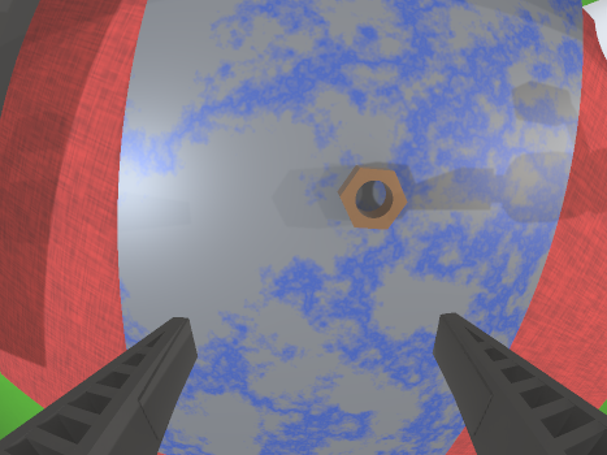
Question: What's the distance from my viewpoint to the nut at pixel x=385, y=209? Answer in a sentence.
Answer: Its depth is about 208 mm.

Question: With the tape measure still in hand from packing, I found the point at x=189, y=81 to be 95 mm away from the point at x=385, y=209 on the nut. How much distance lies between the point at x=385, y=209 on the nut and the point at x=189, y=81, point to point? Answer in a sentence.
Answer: It's 95 mm.

